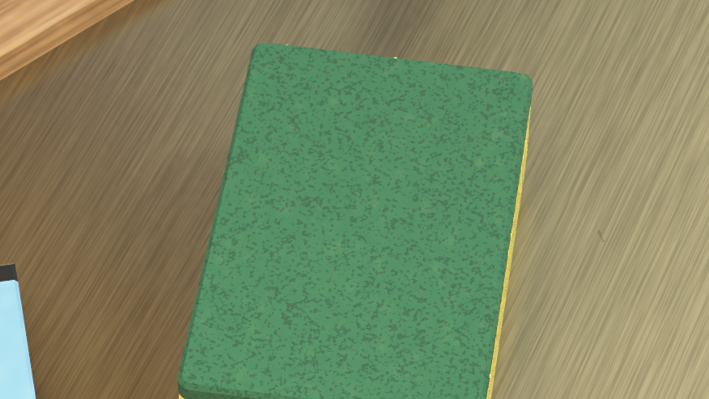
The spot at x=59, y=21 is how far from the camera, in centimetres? 76.5 centimeters
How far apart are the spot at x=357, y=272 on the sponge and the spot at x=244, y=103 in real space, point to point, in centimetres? 5.5 centimeters
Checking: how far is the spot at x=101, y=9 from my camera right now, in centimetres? 77.4 centimeters
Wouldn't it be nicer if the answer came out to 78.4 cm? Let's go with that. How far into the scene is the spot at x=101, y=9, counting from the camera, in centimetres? 77.4 centimeters
